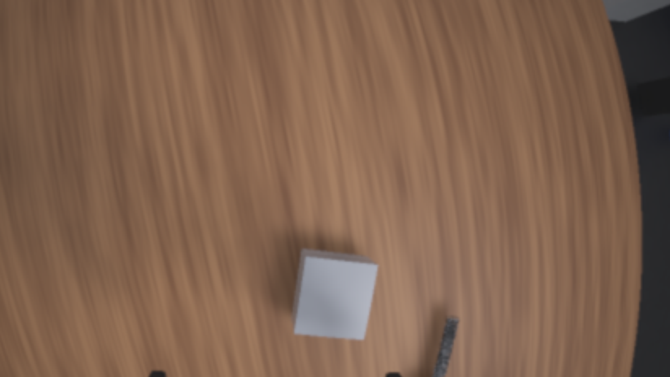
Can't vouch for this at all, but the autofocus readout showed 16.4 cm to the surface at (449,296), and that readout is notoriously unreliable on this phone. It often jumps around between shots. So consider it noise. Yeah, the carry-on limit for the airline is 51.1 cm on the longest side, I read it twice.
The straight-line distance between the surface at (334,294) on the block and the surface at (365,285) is 1.5 cm.
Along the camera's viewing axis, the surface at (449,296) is 21.8 cm out.
